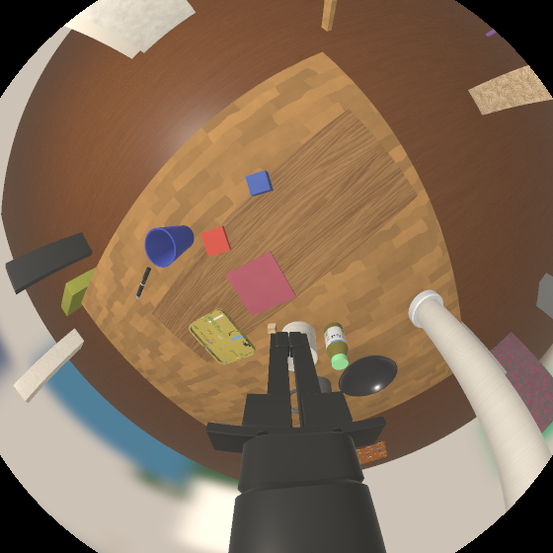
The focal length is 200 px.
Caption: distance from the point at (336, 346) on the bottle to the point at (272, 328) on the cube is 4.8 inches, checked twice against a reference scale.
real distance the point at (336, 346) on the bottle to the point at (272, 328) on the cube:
4.8 inches
